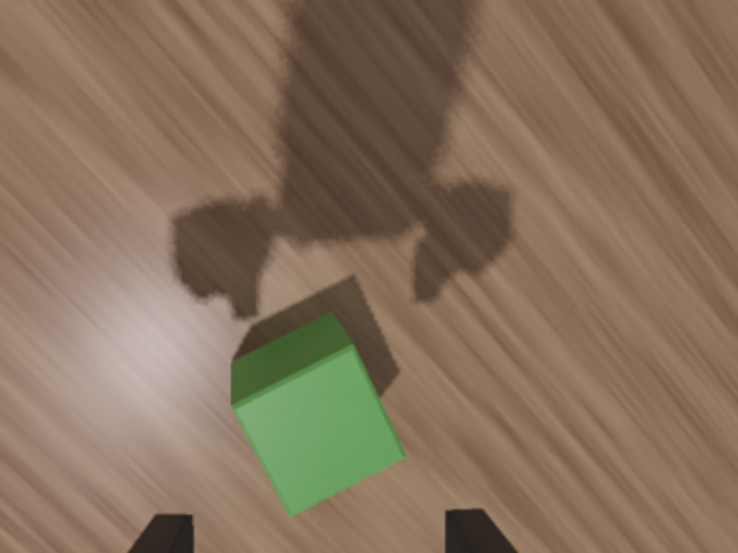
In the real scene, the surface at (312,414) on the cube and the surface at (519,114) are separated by 0.153 m, point to point.
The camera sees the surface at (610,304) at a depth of 0.282 m.
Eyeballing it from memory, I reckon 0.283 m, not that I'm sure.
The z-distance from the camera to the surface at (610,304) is 0.282 m.
